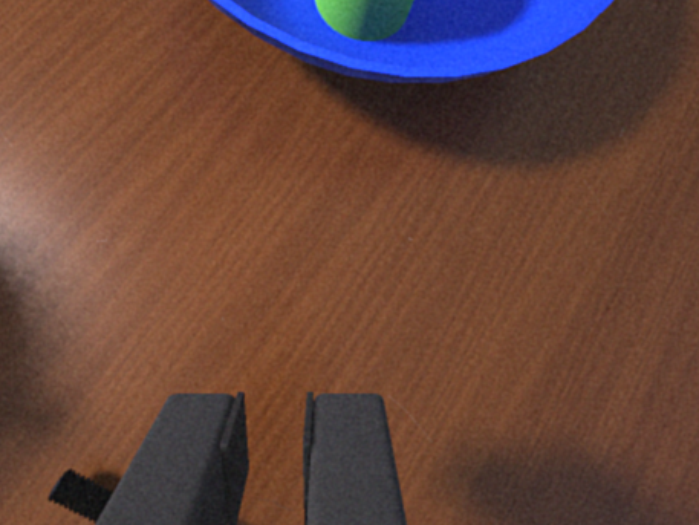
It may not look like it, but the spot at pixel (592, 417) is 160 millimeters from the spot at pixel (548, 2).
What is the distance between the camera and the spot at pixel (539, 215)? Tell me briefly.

The camera sees the spot at pixel (539, 215) at a depth of 194 millimeters.

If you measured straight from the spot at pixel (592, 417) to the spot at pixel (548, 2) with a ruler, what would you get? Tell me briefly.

From the spot at pixel (592, 417) to the spot at pixel (548, 2) it is 160 millimeters.

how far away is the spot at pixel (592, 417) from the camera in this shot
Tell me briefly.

The range from the camera to the spot at pixel (592, 417) is 180 millimeters.

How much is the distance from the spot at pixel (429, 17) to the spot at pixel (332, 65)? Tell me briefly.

From the spot at pixel (429, 17) to the spot at pixel (332, 65) it is 80 millimeters.

